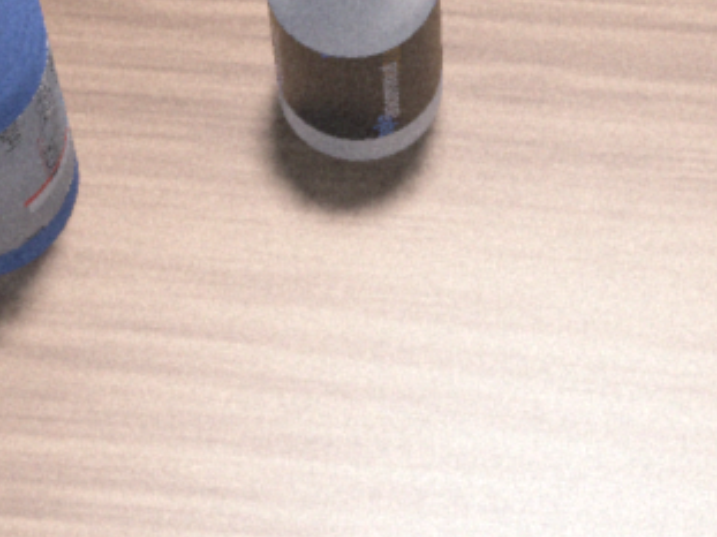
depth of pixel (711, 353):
122.1 centimetres.
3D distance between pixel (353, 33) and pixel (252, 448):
12.9 centimetres.
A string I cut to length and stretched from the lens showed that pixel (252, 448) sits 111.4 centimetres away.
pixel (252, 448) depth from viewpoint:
111.4 centimetres.
